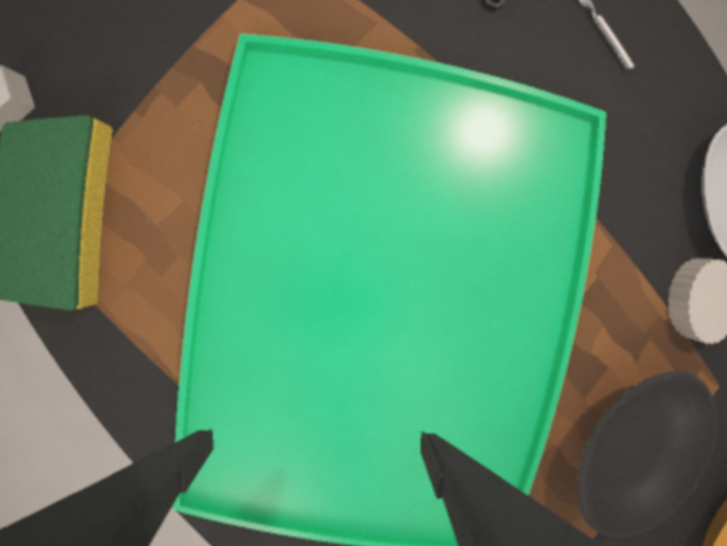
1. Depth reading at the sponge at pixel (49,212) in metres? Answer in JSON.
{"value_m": 0.216}
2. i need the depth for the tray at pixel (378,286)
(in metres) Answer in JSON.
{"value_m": 0.253}
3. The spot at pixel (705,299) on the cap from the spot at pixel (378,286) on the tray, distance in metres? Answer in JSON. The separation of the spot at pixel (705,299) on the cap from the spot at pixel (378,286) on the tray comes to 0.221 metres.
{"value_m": 0.221}
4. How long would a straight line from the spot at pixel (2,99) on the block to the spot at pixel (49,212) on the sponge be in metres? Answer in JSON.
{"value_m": 0.092}
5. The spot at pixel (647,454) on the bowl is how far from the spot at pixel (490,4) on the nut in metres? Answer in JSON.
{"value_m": 0.326}
